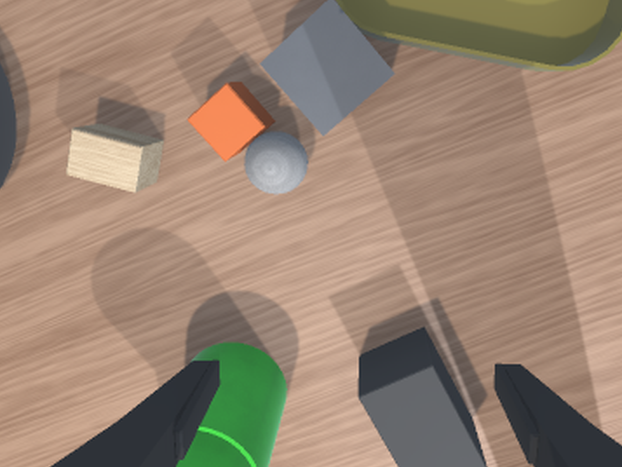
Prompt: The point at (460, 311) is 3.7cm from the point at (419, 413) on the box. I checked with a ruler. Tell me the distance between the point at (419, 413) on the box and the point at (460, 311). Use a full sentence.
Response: The vector from the point at (419, 413) on the box to the point at (460, 311) has a length of 3.7cm.

